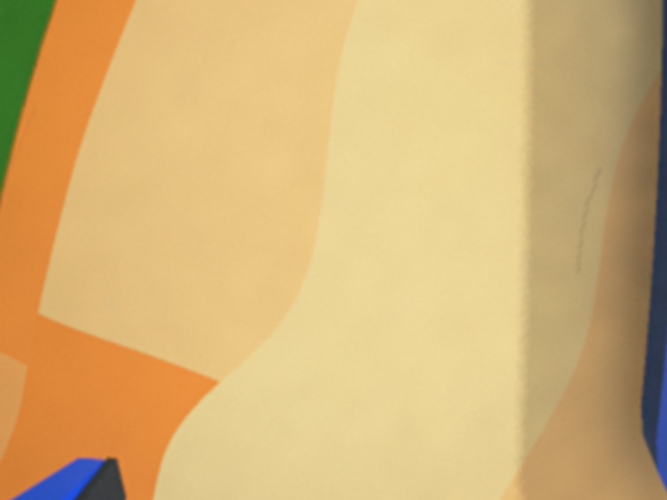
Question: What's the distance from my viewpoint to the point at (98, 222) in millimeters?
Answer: The depth is 157 mm.

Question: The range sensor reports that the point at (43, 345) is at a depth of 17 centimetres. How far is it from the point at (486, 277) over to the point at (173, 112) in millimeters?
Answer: 72 mm

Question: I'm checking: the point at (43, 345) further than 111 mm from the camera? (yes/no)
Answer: Yes

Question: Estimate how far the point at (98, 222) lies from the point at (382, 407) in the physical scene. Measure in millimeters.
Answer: I get 73 mm.

